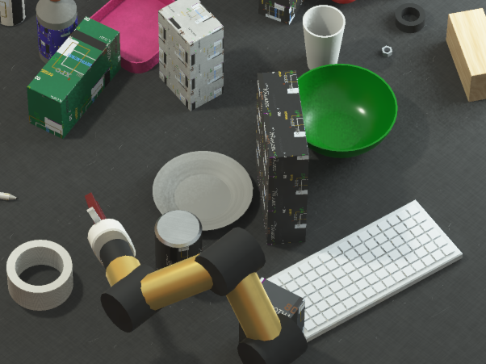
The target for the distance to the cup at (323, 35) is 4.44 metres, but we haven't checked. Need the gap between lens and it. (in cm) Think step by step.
Actual span: about 6.4 cm
Endpoints: (304, 38), (343, 34)
Span in the image = sqrt((343 - 304)^2 + (38 - 34)^2) = 39 px
Focal length: about 3160 px
Distance from the camera = focal length * actual span / span in the image = 3160 * 6.4 / 39 = 518.6 cm
